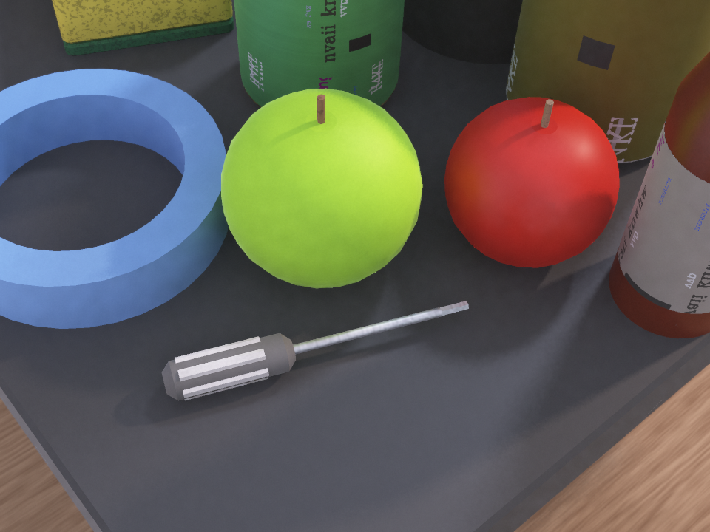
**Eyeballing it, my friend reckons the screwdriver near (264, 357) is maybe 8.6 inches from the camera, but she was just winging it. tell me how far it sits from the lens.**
That's 12.4 inches.

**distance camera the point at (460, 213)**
About 13.2 inches.

